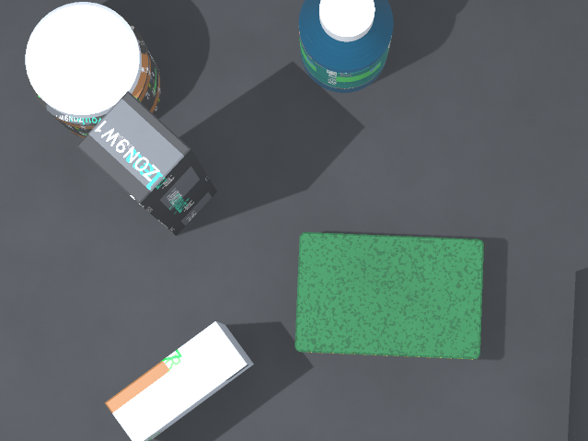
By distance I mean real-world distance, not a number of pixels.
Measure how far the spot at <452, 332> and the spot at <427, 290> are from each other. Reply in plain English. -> Just about 0.028m.
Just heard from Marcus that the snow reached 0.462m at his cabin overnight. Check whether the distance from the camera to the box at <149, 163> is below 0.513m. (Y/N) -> N
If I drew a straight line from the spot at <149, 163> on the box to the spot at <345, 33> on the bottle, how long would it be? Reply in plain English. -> Somewhere around 0.151m.
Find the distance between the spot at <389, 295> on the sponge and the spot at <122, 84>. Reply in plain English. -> approx 0.199m
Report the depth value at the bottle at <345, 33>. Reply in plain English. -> Close to 0.851m.
